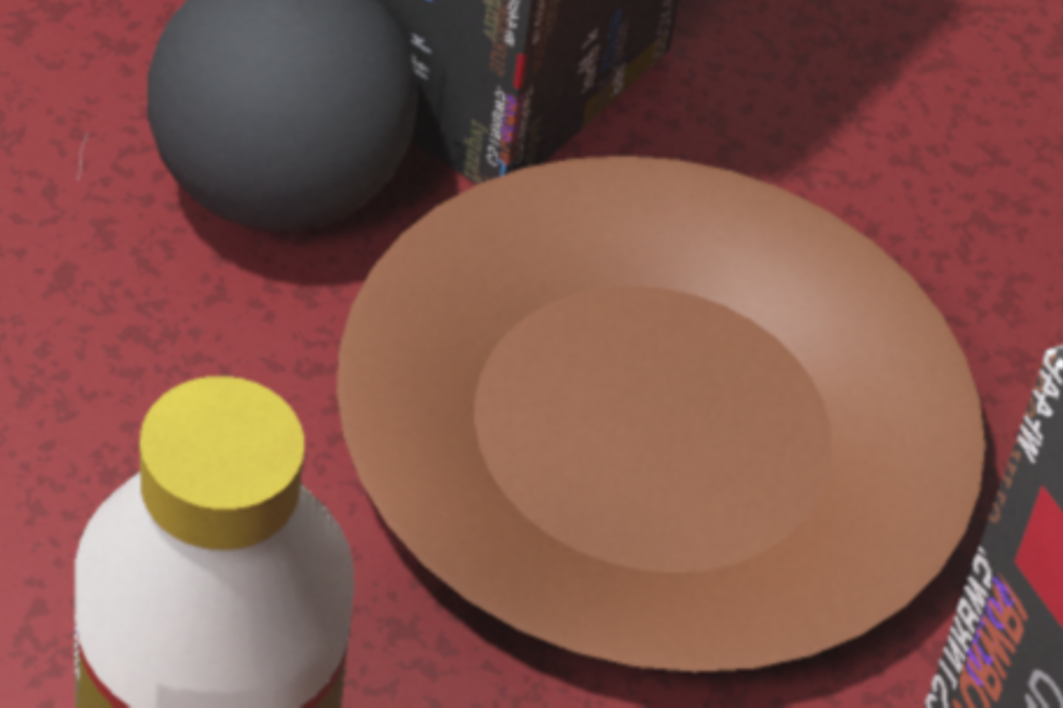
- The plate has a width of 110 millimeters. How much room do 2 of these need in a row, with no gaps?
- 220 millimeters
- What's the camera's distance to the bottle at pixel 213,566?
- 438 millimeters
